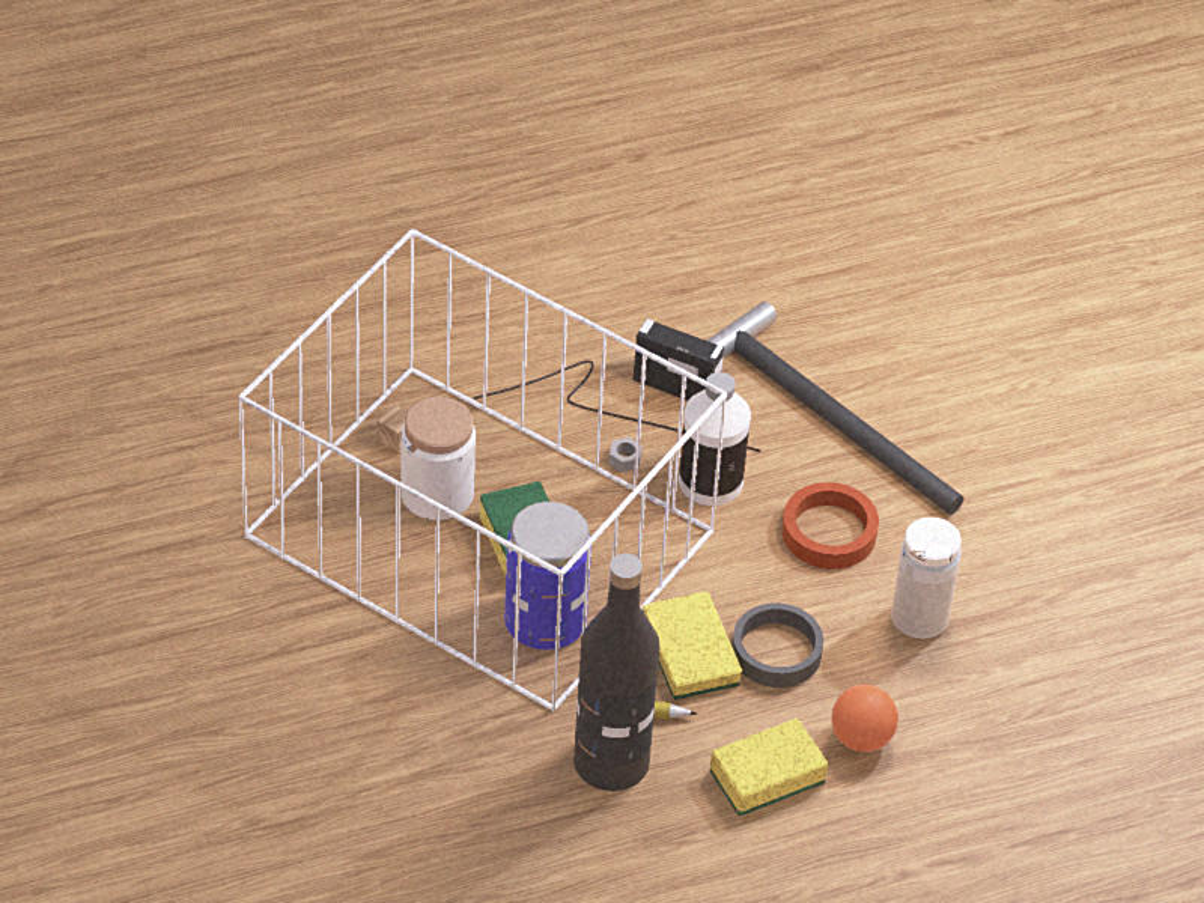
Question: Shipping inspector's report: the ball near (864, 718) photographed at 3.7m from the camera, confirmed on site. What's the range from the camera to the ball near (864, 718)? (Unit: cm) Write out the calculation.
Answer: Depth = 370.0 cm, as given
There's nothing to calculate: the depth is 370.0 cm.
